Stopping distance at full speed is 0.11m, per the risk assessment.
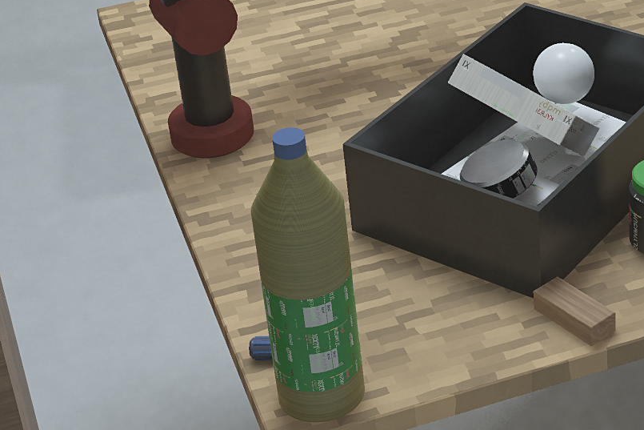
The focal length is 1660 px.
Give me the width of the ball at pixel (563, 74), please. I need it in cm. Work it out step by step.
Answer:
Depth ≈ 196.4 cm
Endpoints: (534, 73), (594, 73)
Size in the image = 594 − 534 = 60 px
Actual size = depth × size in the image / focal length = 196.4 × 60 / 1660 = 7.1 cm
